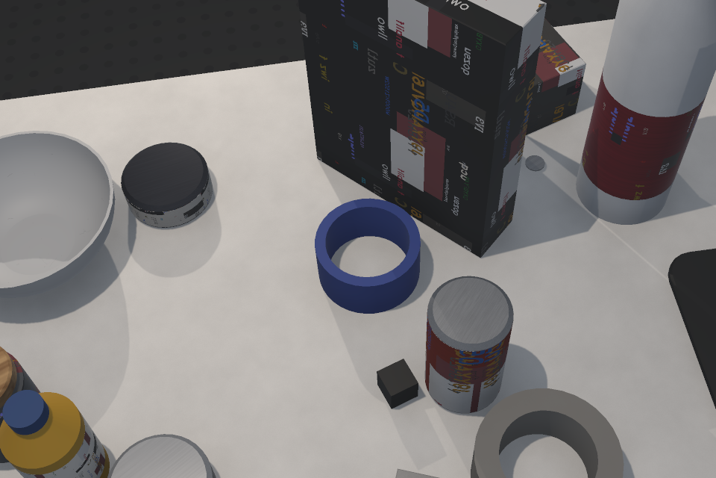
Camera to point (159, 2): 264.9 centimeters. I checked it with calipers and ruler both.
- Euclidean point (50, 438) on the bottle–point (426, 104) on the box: 47 centimeters
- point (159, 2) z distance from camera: 264.9 centimeters
